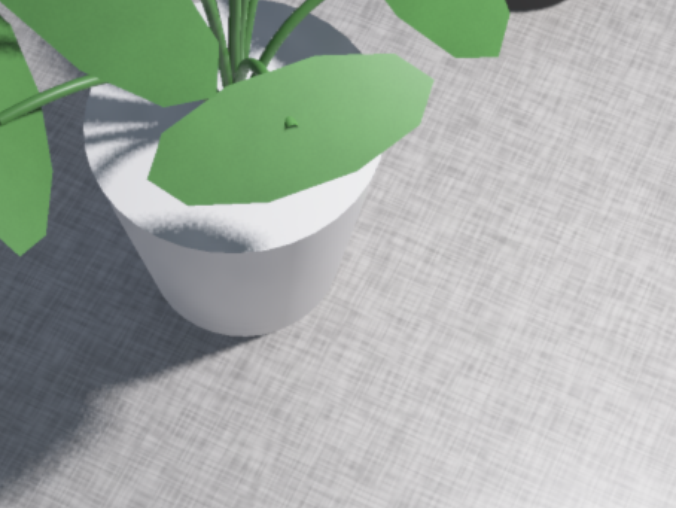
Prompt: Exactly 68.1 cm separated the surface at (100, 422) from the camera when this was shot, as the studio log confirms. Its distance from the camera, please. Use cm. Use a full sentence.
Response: The surface at (100, 422) is at a depth of 68.1 cm.

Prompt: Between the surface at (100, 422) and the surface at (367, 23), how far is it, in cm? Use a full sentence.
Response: The segment joining the surface at (367, 23) and the surface at (100, 422) has a length of 20.5 cm.

